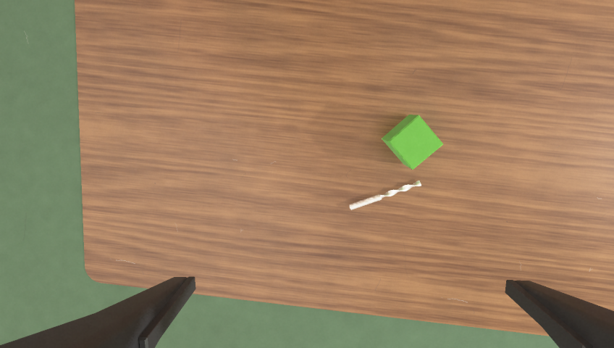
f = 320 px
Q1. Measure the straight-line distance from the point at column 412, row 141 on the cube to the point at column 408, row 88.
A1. Somewhere around 5.4 cm.

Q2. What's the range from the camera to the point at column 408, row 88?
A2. About 27.6 cm from the camera.

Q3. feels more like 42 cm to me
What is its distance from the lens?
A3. It's about 27.6 cm away.

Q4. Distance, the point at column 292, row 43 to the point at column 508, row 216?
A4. Straight line: 25.1 cm.

